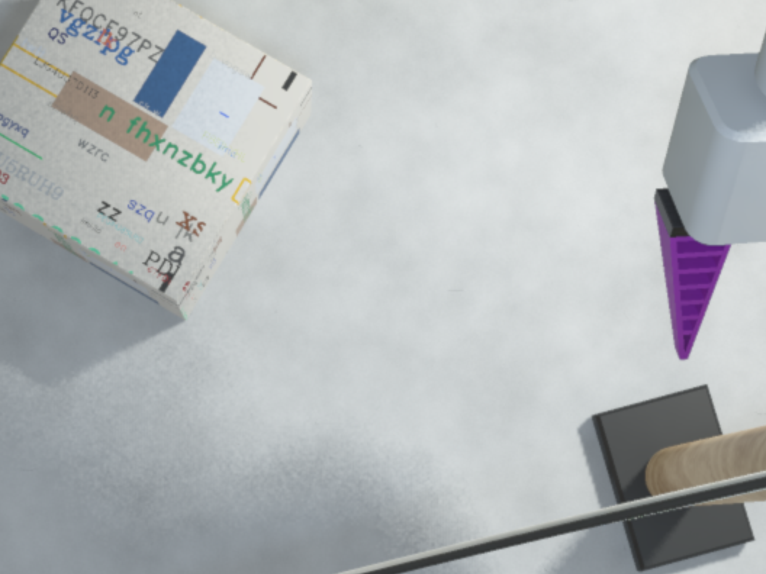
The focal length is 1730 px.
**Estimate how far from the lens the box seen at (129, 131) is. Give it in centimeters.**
83 centimetres

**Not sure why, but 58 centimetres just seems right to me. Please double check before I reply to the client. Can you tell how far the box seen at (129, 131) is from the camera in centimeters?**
83 centimetres

